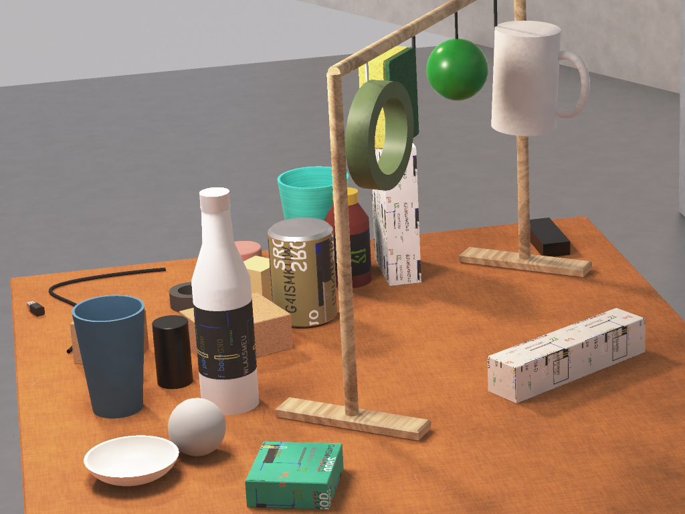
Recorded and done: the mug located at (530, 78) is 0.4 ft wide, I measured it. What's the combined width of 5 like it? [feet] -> 2 ft
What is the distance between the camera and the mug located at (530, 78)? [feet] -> 8.1 ft
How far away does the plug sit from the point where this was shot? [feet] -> 8.5 ft
